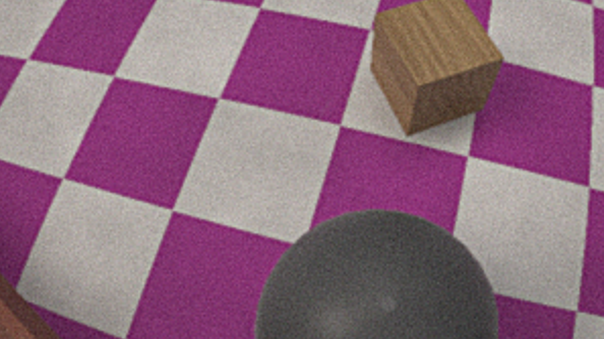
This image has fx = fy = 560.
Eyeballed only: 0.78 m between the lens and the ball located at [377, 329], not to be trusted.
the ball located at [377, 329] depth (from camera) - 0.12 m
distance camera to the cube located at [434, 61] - 0.19 m
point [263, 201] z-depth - 0.2 m
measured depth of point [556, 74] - 0.22 m
